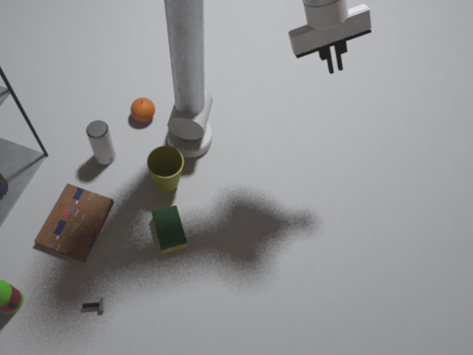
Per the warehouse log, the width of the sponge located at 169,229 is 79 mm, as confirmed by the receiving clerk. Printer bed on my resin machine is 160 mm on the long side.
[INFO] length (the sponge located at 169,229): 128 mm.
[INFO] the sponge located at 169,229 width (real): 79 mm.
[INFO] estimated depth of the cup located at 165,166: 1373 mm.
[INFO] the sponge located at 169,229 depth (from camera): 1234 mm.
